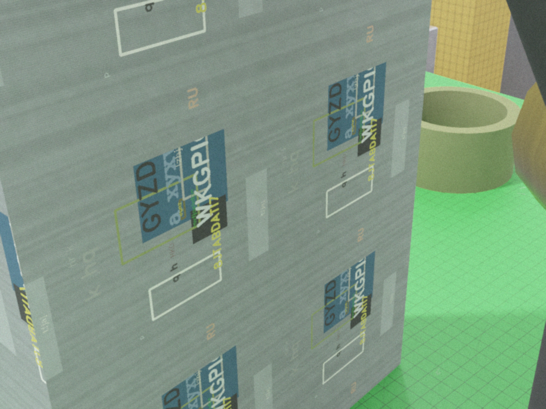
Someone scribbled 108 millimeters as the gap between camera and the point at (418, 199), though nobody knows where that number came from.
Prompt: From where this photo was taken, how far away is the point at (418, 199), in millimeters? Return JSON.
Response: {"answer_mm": 529}

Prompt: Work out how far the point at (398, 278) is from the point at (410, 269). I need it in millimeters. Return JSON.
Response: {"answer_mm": 112}

